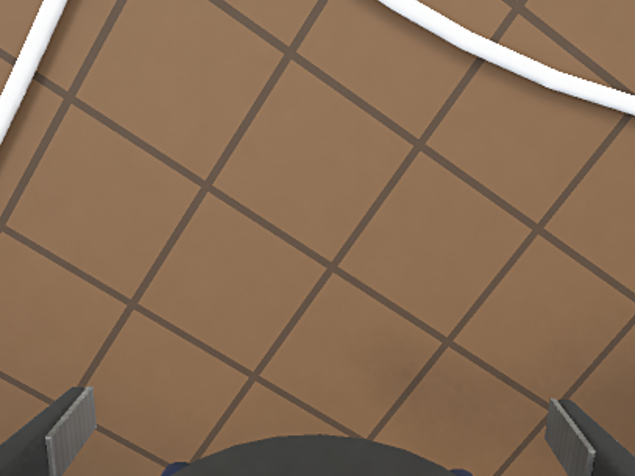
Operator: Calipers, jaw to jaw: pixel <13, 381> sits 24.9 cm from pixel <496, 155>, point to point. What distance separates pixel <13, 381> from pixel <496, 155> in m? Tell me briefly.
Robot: Straight line: 0.249 m.
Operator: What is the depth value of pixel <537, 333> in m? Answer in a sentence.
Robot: The camera is 0.268 m from pixel <537, 333>.
